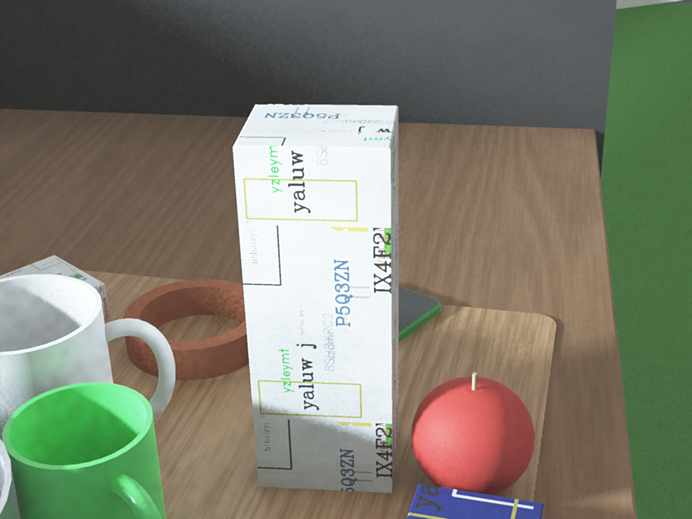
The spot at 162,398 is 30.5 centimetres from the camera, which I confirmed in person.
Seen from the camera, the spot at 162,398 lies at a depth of 30.5 centimetres.
